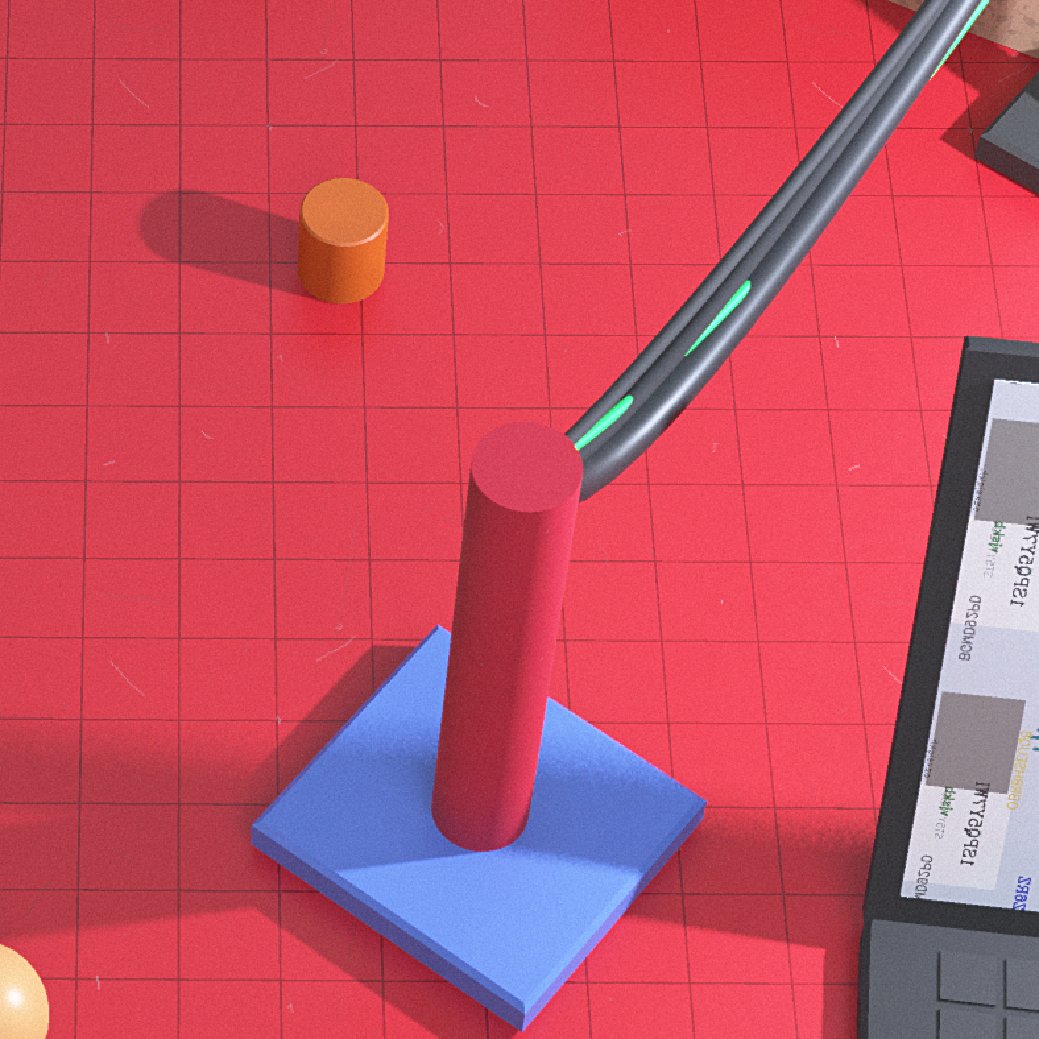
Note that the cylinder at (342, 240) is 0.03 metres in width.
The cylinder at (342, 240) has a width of 0.03 metres.
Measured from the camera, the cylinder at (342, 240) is 1.35 metres away.
